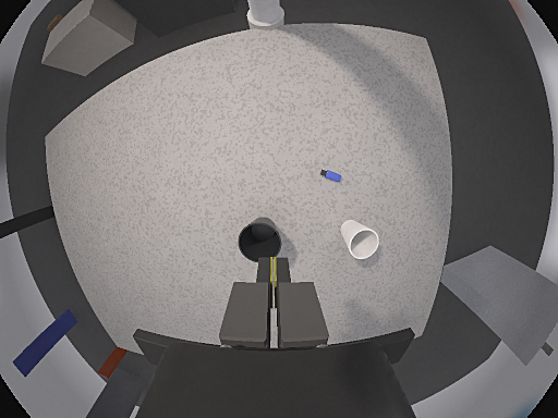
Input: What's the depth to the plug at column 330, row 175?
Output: 42.2cm
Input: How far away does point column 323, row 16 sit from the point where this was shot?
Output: 81cm
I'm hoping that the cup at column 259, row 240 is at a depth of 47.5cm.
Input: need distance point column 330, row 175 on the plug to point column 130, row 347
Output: 113.1cm
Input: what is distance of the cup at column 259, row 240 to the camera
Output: 46.5cm
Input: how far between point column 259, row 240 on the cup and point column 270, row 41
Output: 47.6cm
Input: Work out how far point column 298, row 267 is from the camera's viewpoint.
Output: 48.5cm
